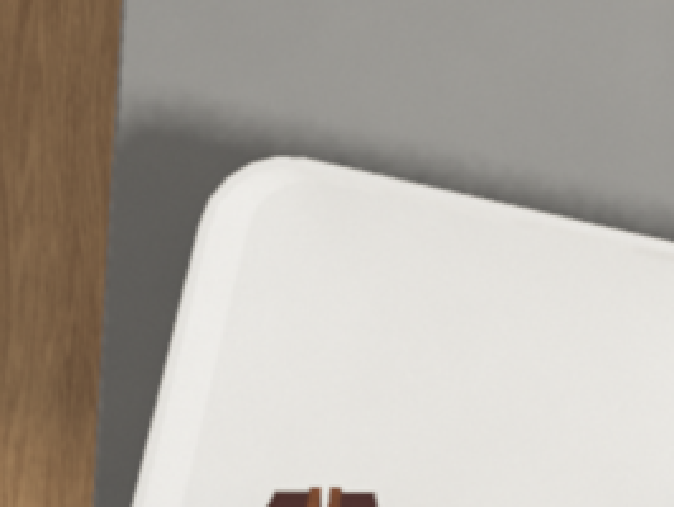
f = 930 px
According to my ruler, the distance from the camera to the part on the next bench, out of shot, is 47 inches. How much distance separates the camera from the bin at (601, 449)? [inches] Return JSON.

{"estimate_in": 11}

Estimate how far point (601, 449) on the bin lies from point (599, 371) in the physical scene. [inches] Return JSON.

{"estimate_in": 0.9}

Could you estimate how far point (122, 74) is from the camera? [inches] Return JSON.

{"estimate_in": 11.4}

